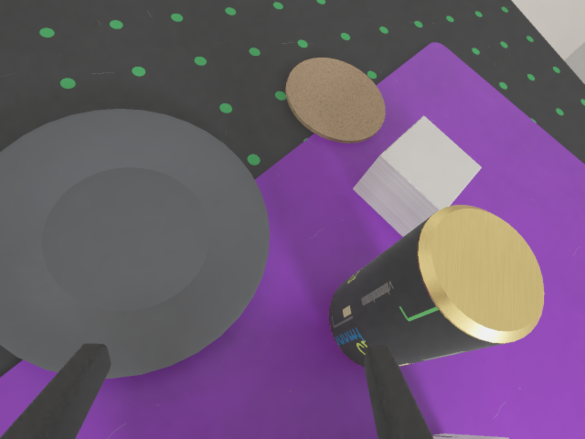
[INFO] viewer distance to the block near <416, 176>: 29 centimeters
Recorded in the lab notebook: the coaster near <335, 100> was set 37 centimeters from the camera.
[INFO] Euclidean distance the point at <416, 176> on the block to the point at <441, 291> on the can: 14 centimeters
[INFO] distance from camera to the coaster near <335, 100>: 37 centimeters
